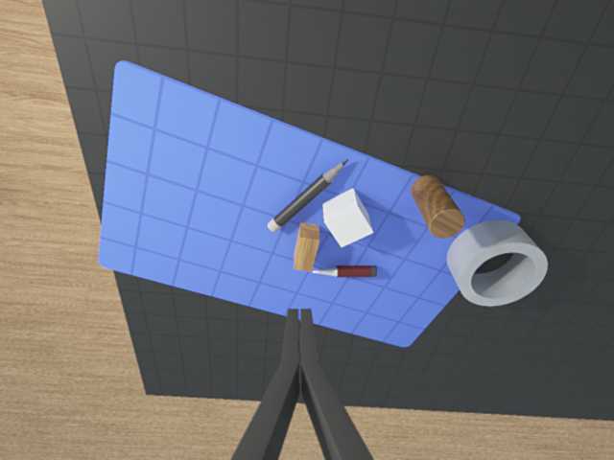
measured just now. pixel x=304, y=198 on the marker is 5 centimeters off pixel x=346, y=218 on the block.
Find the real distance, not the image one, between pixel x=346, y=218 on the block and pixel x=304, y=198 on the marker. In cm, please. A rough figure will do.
5 centimeters
